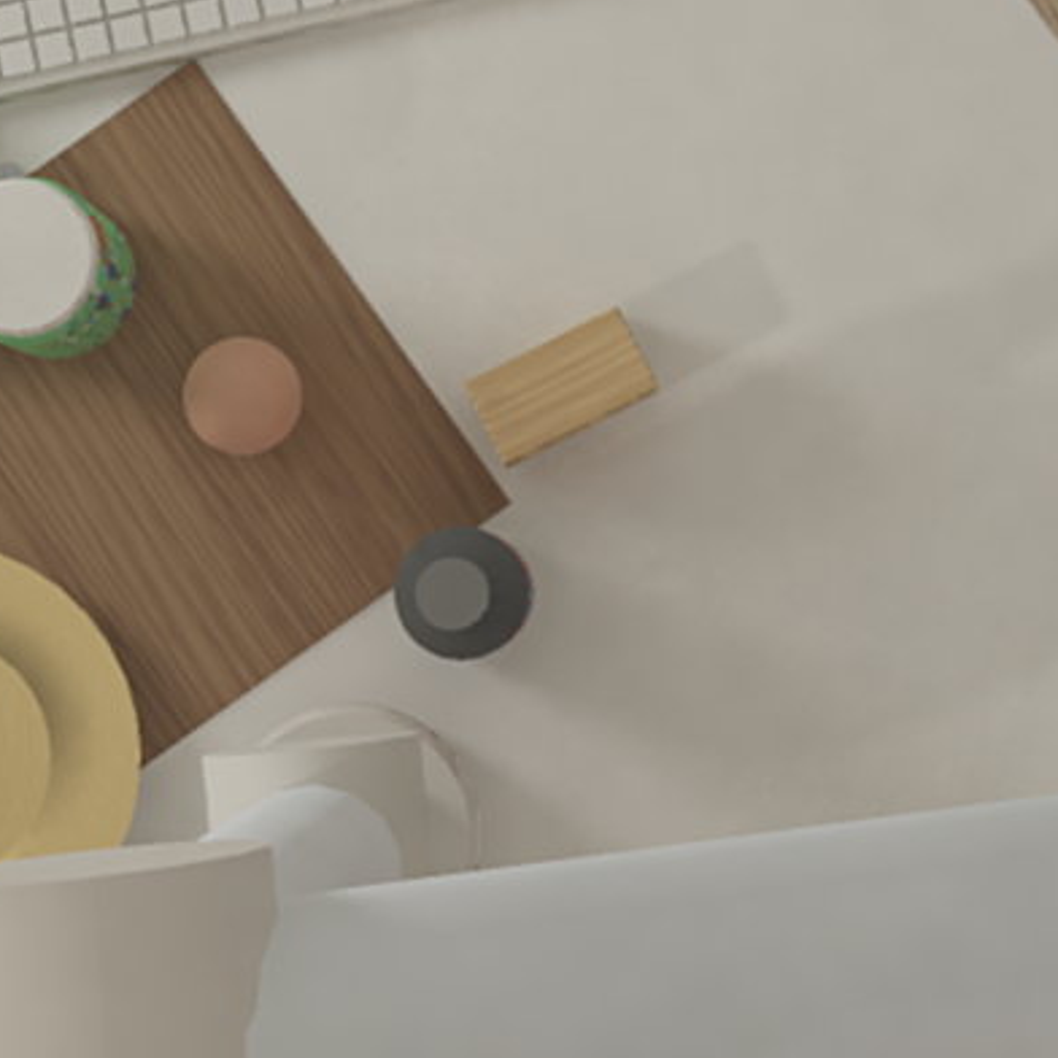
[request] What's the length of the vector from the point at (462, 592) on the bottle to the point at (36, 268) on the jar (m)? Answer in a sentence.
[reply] The point at (462, 592) on the bottle and the point at (36, 268) on the jar are 0.28 m apart.
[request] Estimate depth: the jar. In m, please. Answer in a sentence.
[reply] The jar has a depth from the camera of 1.42 m.
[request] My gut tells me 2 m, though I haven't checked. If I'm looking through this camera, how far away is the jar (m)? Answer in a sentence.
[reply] The depth of the jar is 1.42 m.
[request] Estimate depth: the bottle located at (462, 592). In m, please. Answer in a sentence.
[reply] The camera is separated from the bottle located at (462, 592) by 1.29 m.
